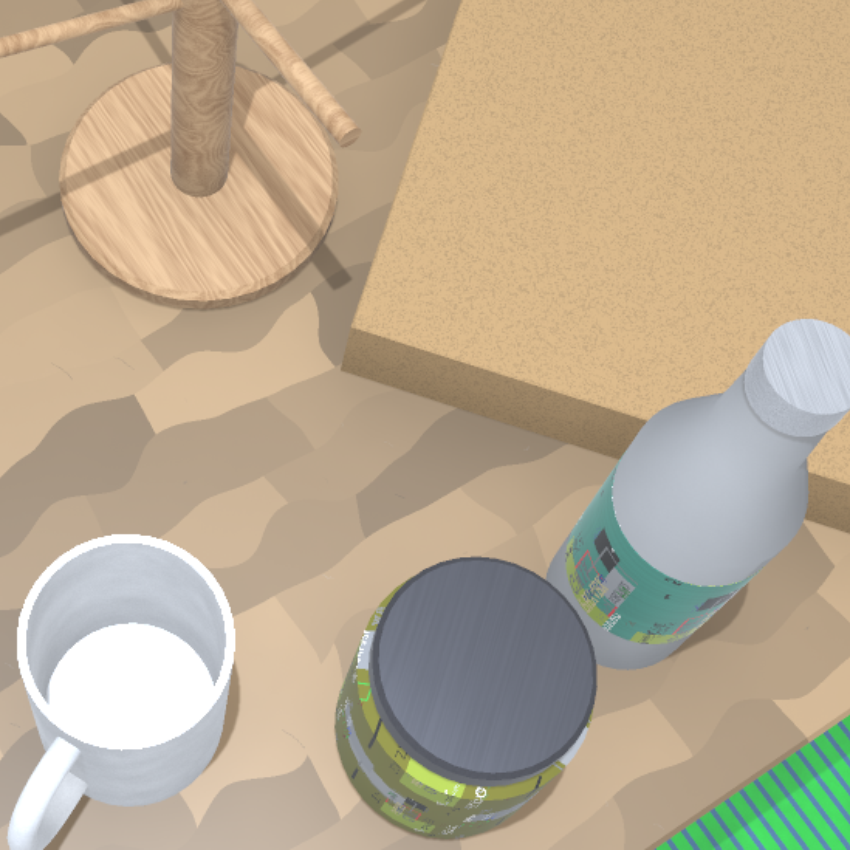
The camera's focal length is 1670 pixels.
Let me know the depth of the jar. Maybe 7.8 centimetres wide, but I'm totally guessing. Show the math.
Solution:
Real span: about 8.1 cm
Opposite edges: (376, 610), (549, 783)
Span in the image = sqrt((549 - 376)^2 + (783 - 610)^2) = 245 px
Distance from the camera = focal length * real span / span in the image = 1670 * 8.1 / 245 = 55.2 cm
